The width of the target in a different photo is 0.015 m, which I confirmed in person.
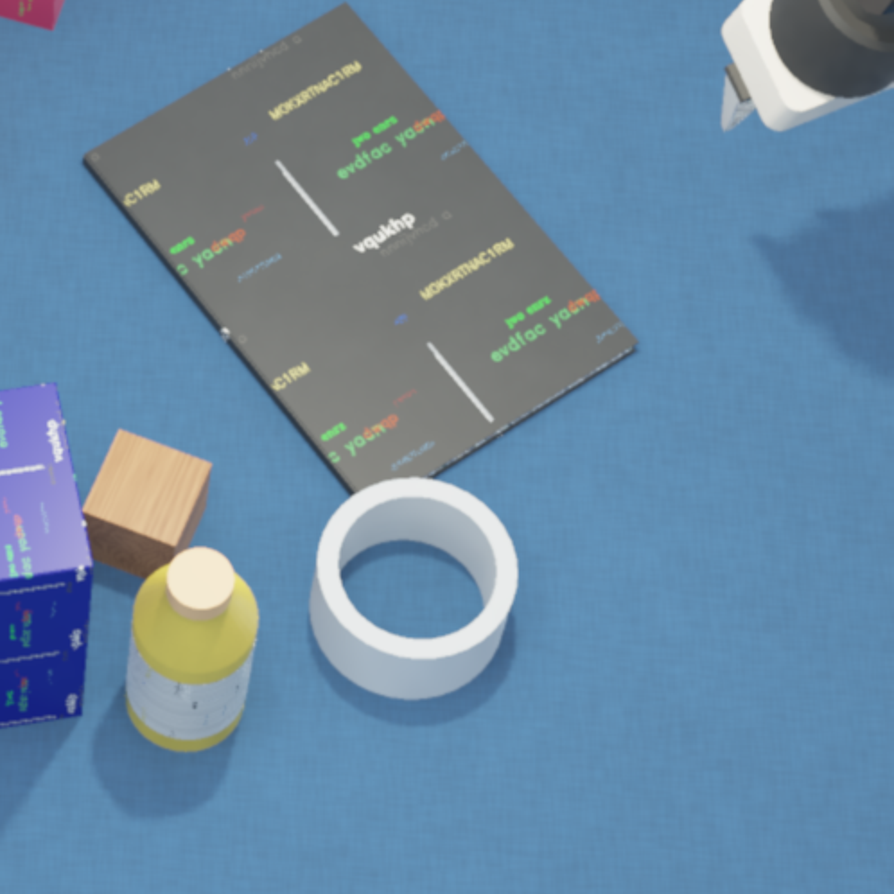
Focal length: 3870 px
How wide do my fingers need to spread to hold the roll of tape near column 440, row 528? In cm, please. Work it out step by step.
Distance from the camera: about 183.3 cm
Endpoints: (317, 565), (507, 612)
Span in pixels = sqrt((507 - 317)^2 + (612 - 565)^2) = 196 px
Physical span = distance from the camera * span in pixels / focal length = 183.3 * 196 / 3870 = 9.3 cm
